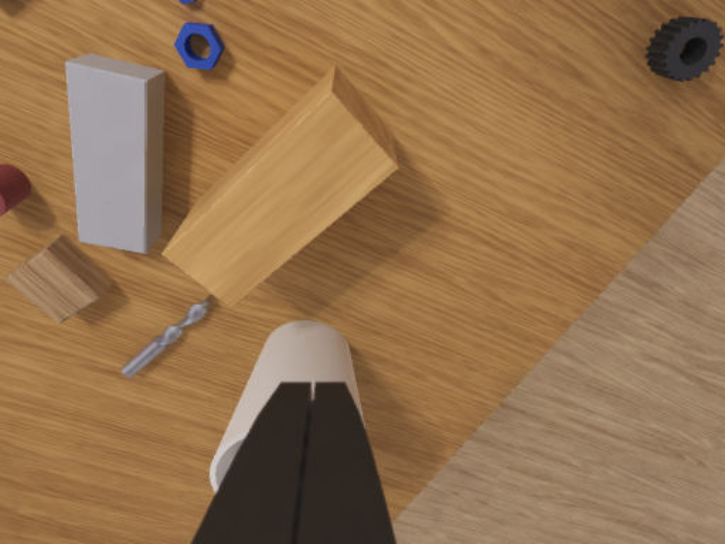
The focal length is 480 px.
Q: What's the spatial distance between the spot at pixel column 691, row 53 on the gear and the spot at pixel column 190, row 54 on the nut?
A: About 24.8 centimetres
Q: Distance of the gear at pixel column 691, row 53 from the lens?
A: About 24.1 centimetres
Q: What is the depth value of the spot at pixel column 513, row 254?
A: About 30.8 centimetres
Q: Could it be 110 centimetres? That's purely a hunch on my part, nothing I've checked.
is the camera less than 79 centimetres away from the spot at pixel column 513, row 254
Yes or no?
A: Yes
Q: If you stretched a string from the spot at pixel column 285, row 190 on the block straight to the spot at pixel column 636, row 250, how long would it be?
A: About 23 centimetres
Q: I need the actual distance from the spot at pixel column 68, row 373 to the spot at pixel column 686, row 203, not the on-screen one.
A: About 119.6 centimetres
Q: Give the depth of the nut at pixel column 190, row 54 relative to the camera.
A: About 23.6 centimetres
